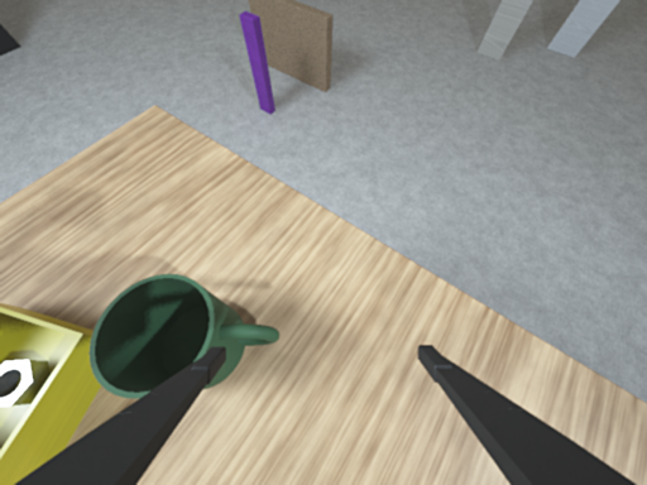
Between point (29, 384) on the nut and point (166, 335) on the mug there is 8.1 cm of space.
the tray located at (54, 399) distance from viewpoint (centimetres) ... 15.4
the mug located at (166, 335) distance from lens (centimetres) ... 19.7
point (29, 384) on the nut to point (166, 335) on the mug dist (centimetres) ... 8.1
